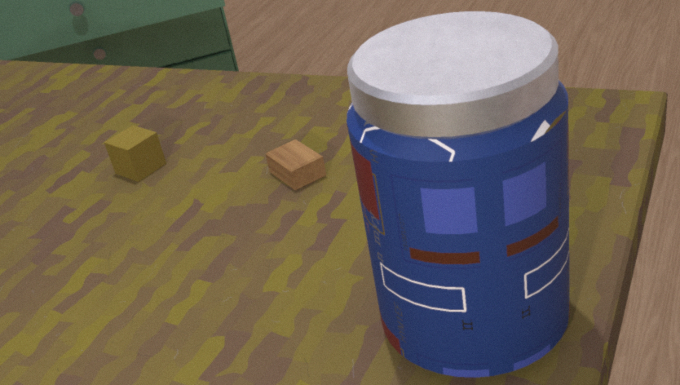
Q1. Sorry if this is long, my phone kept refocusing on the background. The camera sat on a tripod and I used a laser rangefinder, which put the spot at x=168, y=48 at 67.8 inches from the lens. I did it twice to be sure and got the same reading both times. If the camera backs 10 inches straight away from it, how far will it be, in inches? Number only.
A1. 77.8

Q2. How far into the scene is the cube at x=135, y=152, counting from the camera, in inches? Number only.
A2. 17.8

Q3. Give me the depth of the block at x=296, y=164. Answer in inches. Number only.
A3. 16.6

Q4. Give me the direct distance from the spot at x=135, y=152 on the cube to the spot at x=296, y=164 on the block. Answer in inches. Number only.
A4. 3.8

